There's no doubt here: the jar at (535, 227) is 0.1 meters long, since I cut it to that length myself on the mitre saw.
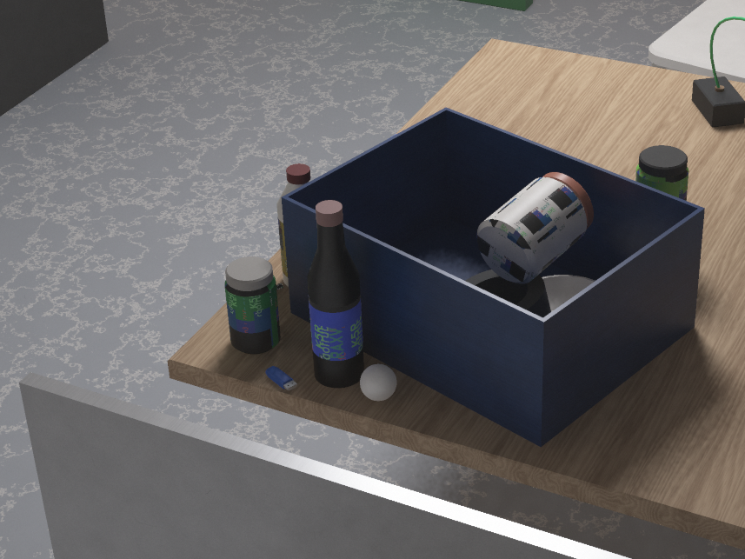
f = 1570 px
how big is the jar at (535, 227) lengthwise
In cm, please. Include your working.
True size = 10.0 cm (your figure)
Answer: 10.0 cm
